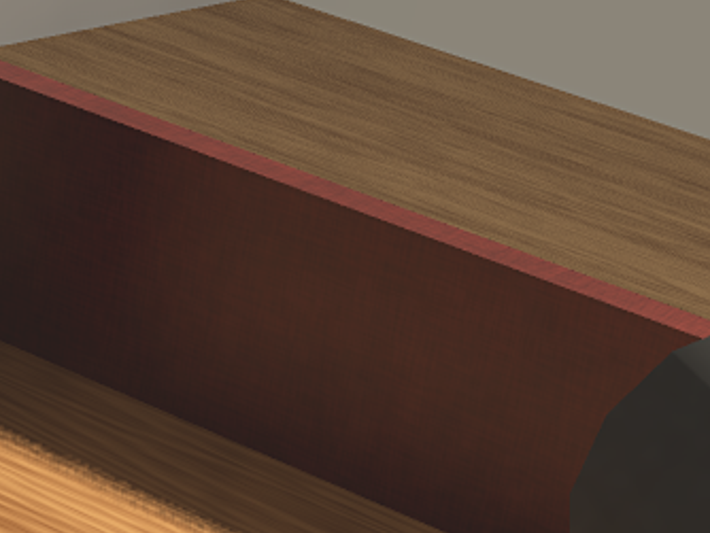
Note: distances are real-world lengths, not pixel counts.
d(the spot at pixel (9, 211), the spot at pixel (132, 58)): 148.5 in
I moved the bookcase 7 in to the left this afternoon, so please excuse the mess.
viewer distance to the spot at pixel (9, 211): 41.8 in
